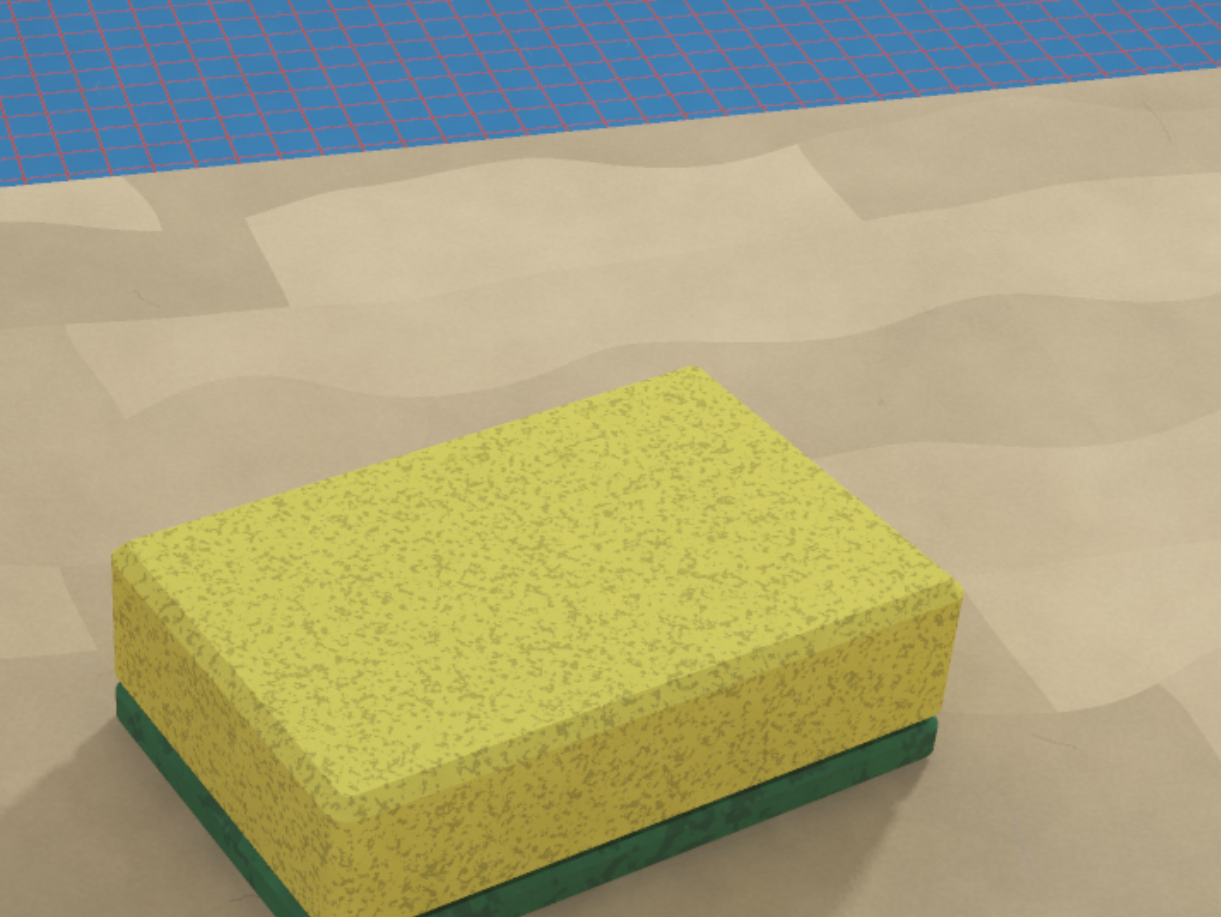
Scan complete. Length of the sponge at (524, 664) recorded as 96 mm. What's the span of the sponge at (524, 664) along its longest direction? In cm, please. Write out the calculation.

Physical span ≈ 9.6 cm, as given
No estimate is needed, so the answer is 9.6 cm.
